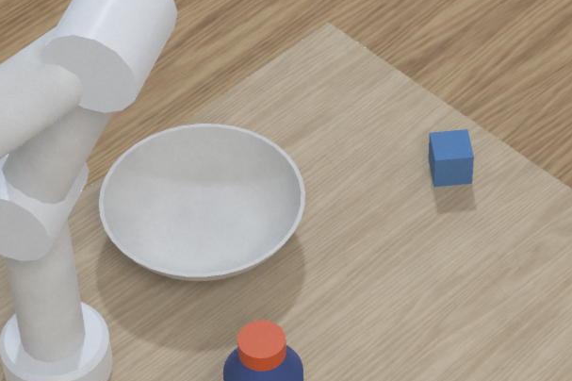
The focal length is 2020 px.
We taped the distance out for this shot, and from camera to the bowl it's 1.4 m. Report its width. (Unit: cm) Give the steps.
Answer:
Distance from the camera = 140.0 cm (given)
Edge pixels: (99, 202), (303, 202)
Span in pixels = 303 − 99 = 204 px
Physical span = distance from the camera × span in pixels ÷ focal length = 140.0 × 204 ÷ 2020 = 14.1 cm
